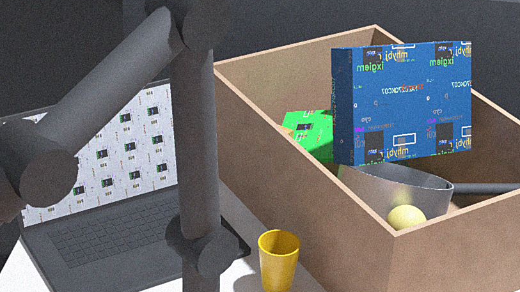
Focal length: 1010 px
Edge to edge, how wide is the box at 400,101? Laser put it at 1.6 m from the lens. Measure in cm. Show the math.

Depth = 160.0 cm (given)
Opposite edges: (400, 44), (403, 159)
Span in the image = √((403 − 400)² + (159 − 44)²) = 115 px
True span = depth × span in the image / focal length = 160.0 × 115 / 1010 = 18.2 cm
